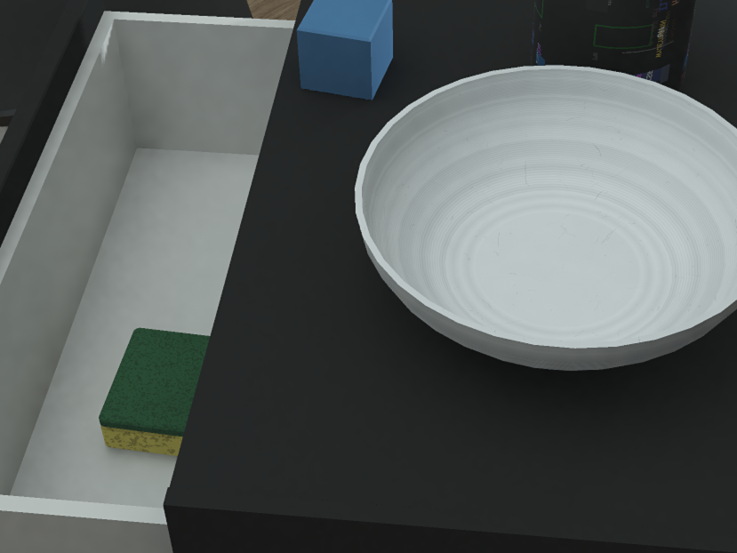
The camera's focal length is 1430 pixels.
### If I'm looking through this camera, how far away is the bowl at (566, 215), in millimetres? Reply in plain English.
Seen from the camera, the bowl at (566, 215) lies at a depth of 680 millimeters.

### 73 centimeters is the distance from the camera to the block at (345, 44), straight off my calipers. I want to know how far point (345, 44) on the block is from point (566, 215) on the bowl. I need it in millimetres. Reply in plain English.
Point (345, 44) on the block and point (566, 215) on the bowl are 148 millimeters apart.

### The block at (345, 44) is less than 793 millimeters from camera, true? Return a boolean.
True

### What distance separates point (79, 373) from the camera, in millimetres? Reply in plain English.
Along the camera's viewing axis, point (79, 373) is 805 millimeters out.

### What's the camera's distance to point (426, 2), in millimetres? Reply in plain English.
The camera is separated from point (426, 2) by 816 millimeters.

